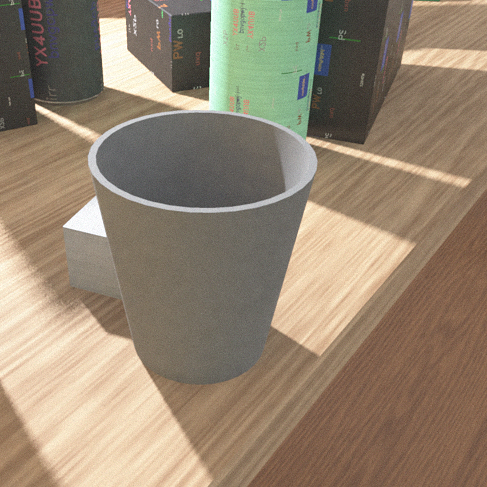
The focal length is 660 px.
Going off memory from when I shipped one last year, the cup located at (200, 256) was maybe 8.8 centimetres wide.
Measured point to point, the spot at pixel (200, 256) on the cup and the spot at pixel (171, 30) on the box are 36.1 centimetres apart.
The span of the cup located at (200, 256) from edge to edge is 7.8 centimetres.
